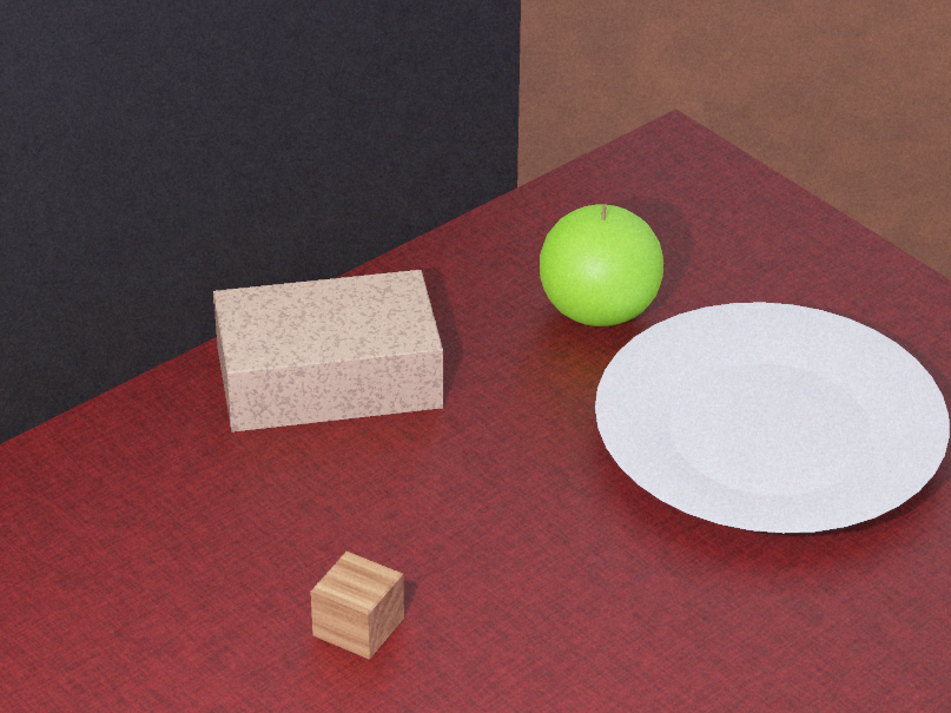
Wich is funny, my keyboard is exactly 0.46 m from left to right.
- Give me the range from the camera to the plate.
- About 1.58 m
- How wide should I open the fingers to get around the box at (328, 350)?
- About 0.09 m
